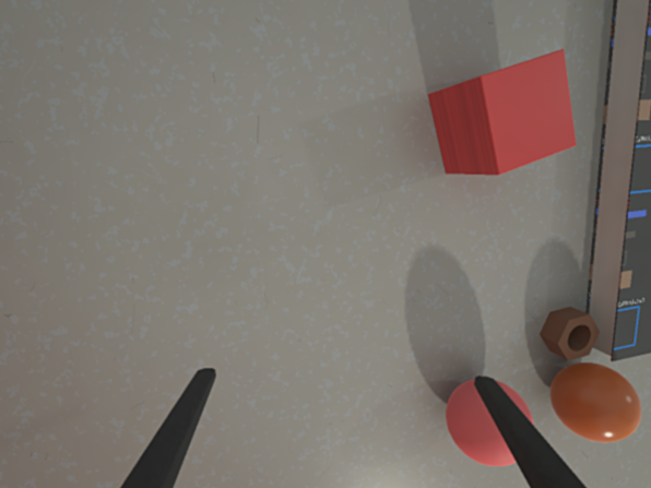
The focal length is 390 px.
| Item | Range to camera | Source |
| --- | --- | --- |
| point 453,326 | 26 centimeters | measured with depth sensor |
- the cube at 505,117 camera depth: 19 centimeters
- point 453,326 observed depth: 26 centimeters
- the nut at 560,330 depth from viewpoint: 27 centimeters
